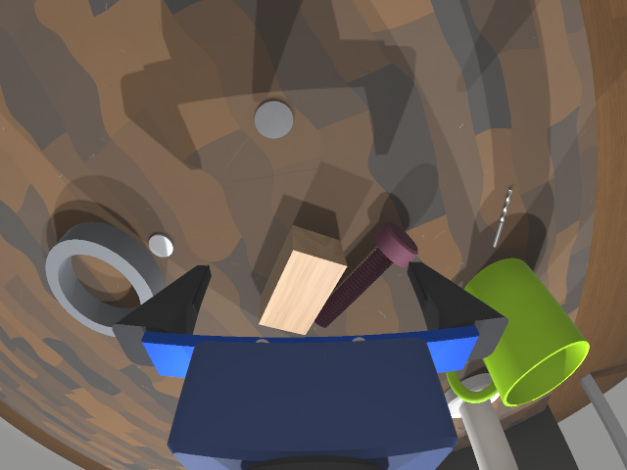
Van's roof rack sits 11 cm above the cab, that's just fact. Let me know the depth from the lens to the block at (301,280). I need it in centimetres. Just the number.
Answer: 20.6
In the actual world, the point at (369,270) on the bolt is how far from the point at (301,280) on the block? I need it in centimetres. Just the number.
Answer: 4.8
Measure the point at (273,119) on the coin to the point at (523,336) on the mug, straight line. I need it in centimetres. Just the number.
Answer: 22.2
